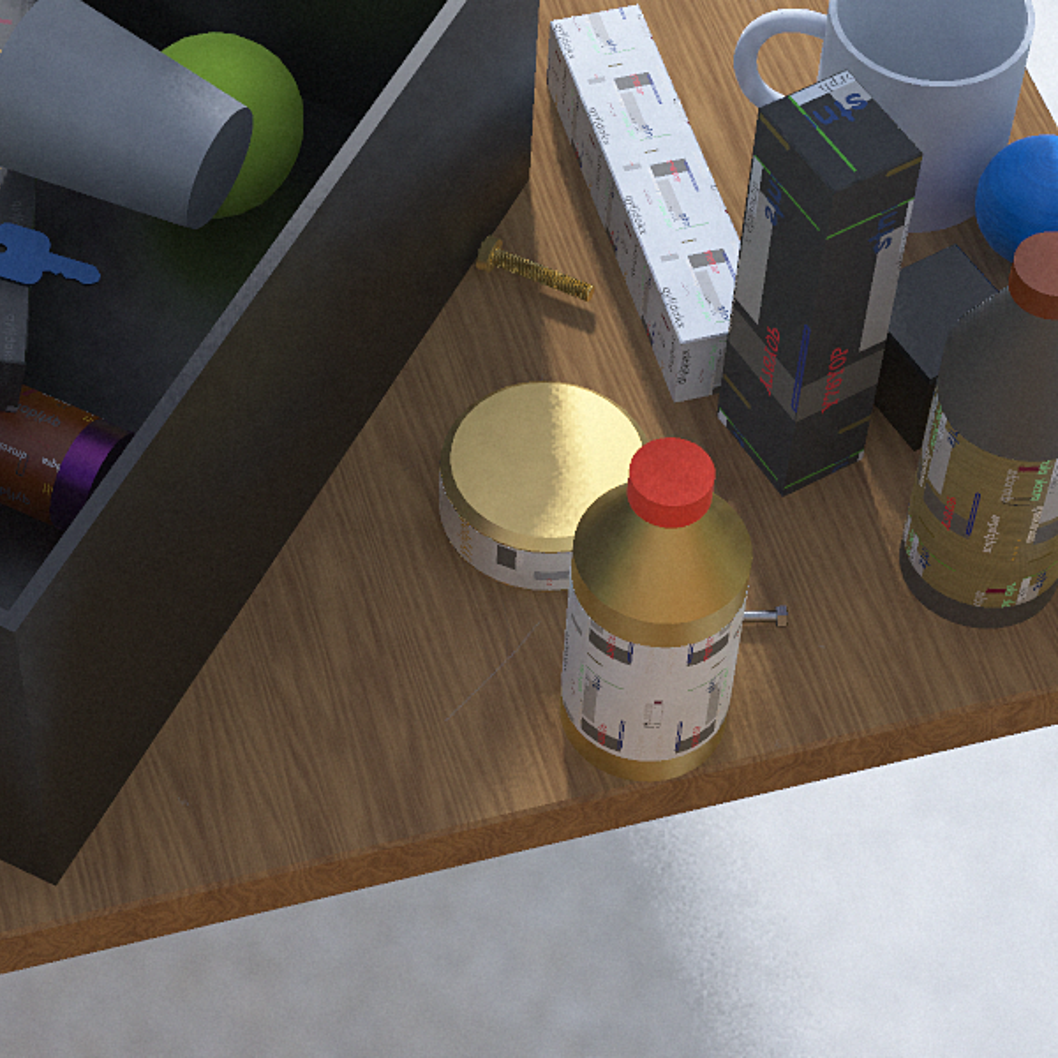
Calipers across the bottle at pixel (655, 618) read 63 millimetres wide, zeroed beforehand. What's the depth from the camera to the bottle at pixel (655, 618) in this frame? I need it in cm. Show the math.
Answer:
Real size ≈ 6.3 cm (given)
Edge pixels: (569, 597), (742, 621)
Size in the image = √((742 − 569)² + (621 − 597)²) = 175 px
Focal length ≈ 3260 px
Depth = focal length × real size / size in the image = 3260 × 6.3 / 175 = 117.4 cm
